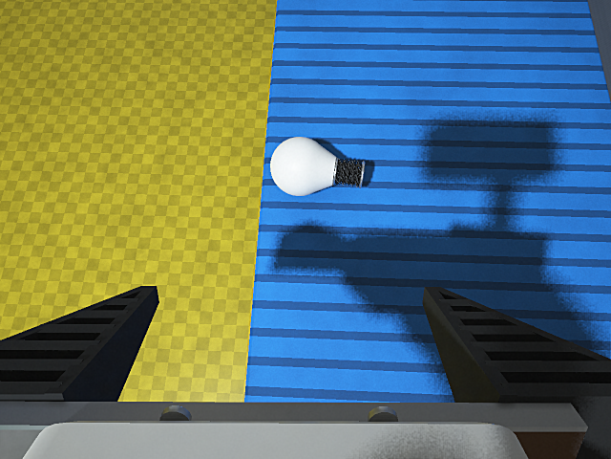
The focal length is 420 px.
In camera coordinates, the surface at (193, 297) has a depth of 1050 mm.
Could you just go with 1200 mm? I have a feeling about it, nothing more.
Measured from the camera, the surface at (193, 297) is 1050 mm away.
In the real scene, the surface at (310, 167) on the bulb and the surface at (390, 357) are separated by 113 mm, point to point.
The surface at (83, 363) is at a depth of 82 mm.
